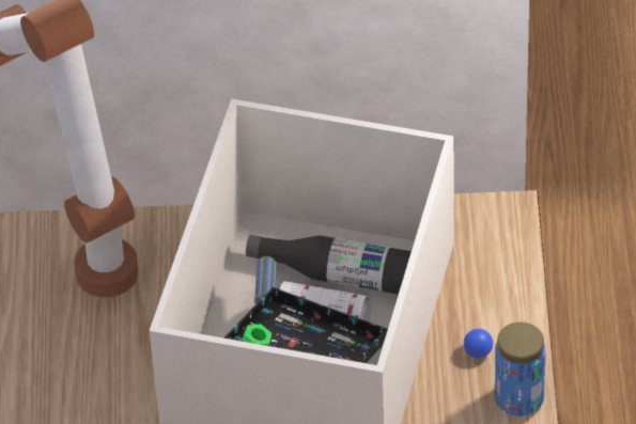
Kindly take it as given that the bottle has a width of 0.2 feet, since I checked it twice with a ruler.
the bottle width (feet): 0.2
